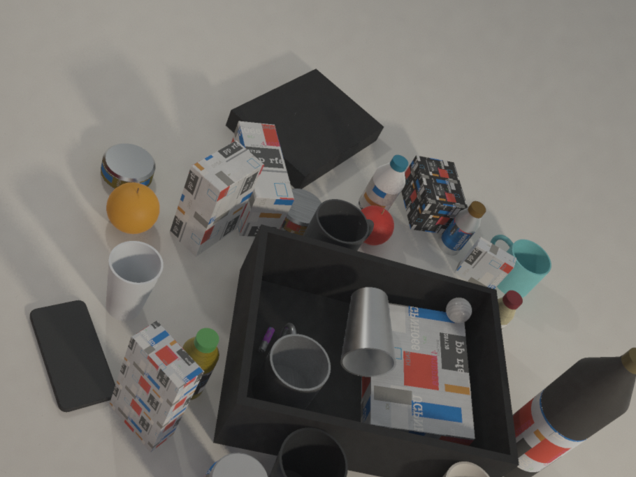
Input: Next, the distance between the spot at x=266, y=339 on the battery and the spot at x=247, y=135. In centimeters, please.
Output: 35.5 centimeters
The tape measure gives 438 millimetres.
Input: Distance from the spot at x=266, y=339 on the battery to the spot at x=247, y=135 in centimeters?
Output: 43.8 centimeters
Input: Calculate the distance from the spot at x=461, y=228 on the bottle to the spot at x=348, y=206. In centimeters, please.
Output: 29.8 centimeters
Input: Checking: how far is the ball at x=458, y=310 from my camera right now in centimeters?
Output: 143.8 centimeters
